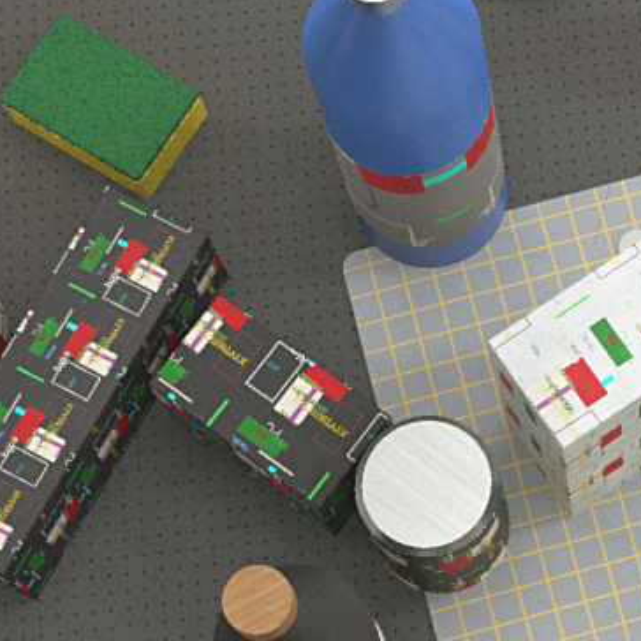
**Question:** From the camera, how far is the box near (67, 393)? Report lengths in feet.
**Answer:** 4.5

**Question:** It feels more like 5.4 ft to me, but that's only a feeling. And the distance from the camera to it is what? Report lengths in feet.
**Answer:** 4.5

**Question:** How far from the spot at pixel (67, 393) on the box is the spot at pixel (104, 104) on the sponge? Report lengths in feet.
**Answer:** 0.6

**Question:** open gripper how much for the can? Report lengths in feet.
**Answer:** 0.2

